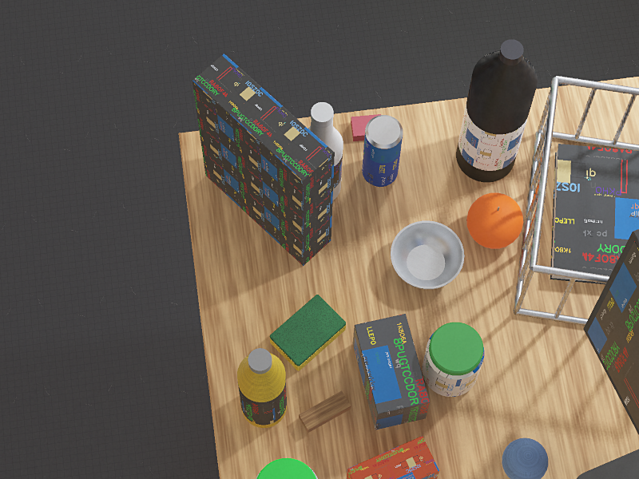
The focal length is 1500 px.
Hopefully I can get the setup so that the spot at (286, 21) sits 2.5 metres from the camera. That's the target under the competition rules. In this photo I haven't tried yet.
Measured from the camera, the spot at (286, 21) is 3.18 metres away.
